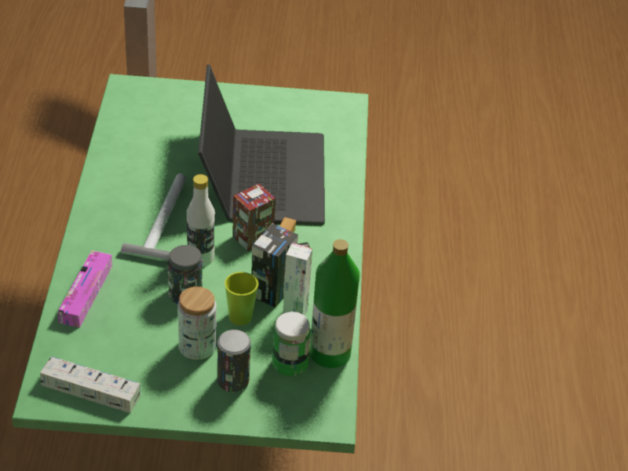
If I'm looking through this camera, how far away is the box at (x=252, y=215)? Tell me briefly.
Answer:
Around 2.91 metres.
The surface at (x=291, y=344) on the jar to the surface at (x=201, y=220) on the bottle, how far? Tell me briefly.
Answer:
approx 0.37 metres
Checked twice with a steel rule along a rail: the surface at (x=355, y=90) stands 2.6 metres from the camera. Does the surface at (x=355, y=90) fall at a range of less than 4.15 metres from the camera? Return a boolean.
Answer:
True
